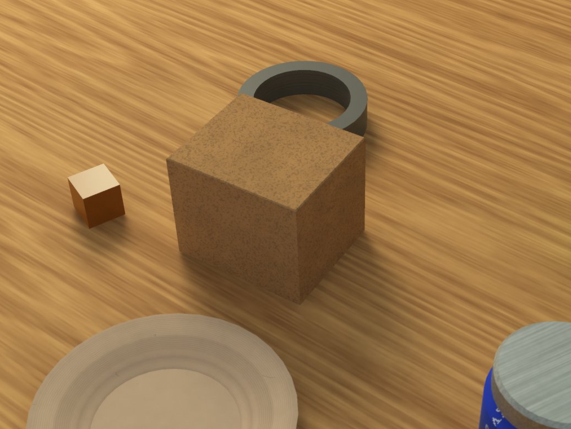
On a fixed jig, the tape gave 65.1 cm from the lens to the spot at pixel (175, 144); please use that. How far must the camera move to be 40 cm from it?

25.1 cm.

